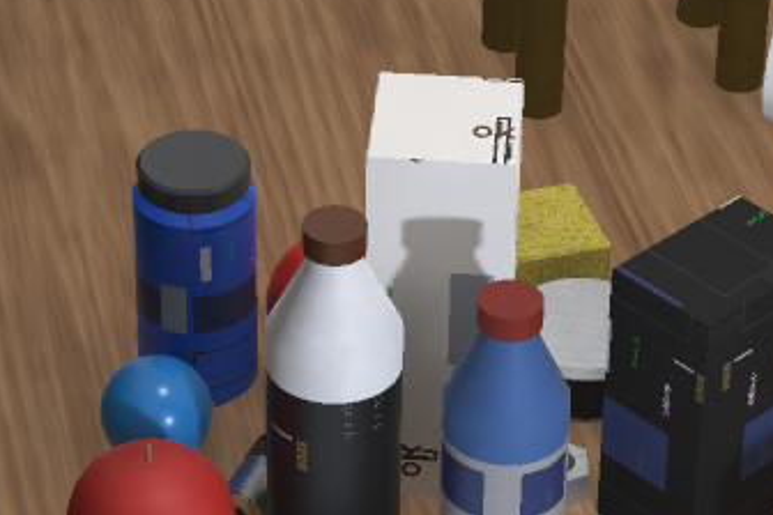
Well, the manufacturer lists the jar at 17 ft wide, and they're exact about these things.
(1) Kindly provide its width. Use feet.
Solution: That 17 ft doesn't fit this picture. I'd estimate 0.2 ft.
